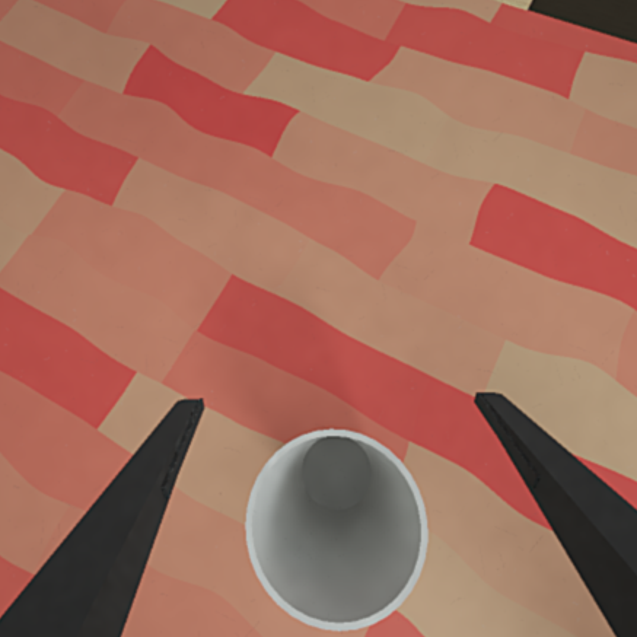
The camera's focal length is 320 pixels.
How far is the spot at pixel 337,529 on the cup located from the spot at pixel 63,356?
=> Looks like 281 millimeters.
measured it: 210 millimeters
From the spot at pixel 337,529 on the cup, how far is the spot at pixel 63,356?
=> I get 210 millimeters.
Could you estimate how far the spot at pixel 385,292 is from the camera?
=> The camera is 214 millimeters from the spot at pixel 385,292.
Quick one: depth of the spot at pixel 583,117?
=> It's 233 millimeters away.
